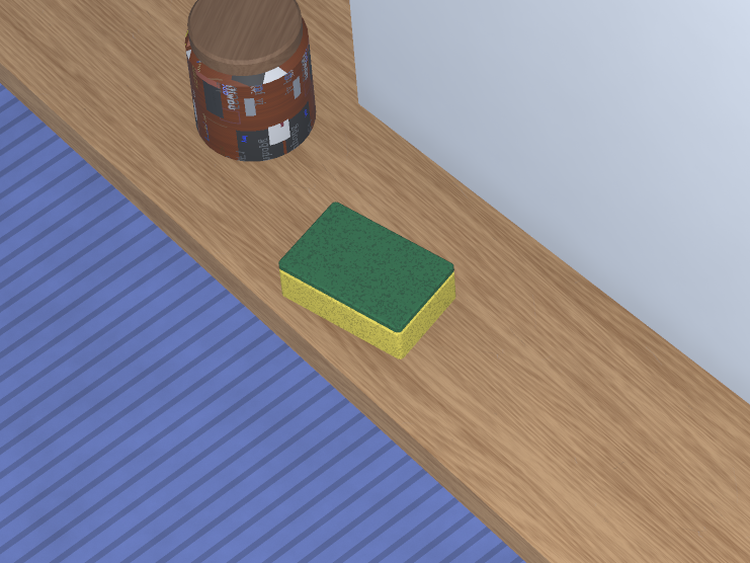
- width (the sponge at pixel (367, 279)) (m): 0.07
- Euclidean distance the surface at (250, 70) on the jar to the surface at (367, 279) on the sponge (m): 0.16
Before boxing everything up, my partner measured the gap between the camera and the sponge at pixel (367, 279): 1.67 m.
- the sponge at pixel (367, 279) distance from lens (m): 1.67
